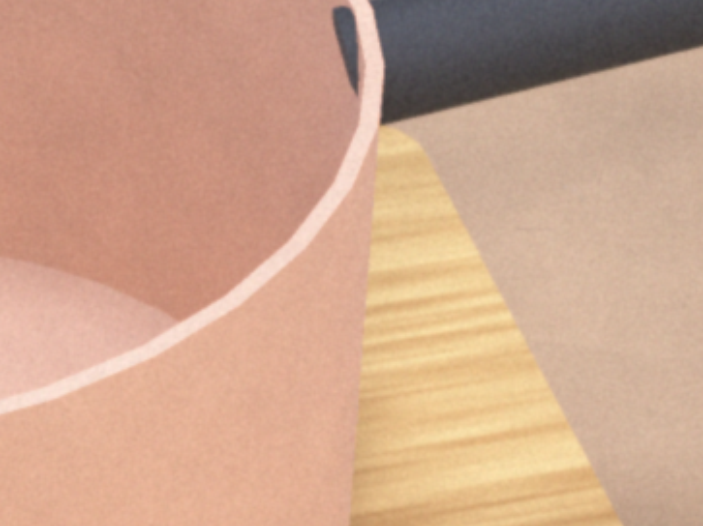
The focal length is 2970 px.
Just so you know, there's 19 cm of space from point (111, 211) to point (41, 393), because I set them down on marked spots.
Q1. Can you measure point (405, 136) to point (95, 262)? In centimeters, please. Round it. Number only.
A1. 9

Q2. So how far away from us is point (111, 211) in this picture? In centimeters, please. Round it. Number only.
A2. 62

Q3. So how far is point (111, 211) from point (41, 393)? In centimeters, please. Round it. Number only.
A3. 19

